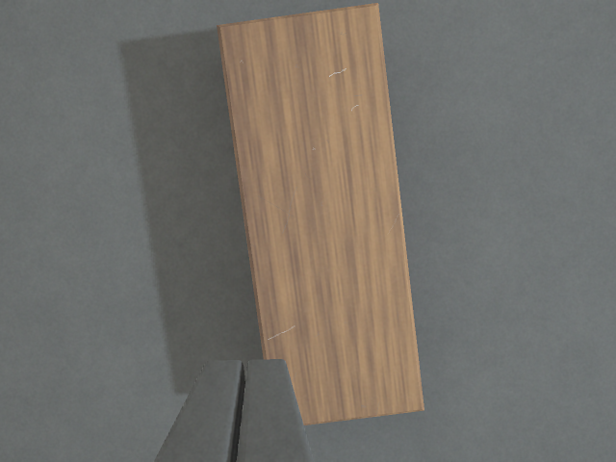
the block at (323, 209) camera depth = 17.3 cm
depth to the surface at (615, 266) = 21.3 cm
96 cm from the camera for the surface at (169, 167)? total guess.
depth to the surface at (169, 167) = 20.2 cm
